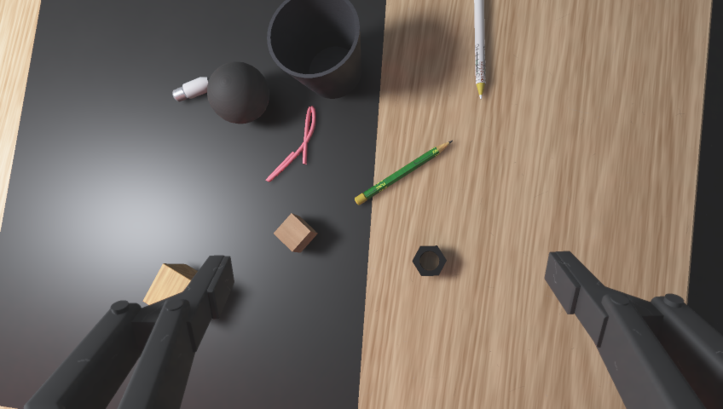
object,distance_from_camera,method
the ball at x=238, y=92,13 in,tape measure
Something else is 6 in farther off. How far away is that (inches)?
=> 19
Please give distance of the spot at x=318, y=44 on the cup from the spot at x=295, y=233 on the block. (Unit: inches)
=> 5.9
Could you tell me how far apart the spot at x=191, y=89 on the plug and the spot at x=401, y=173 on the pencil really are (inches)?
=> 7.4
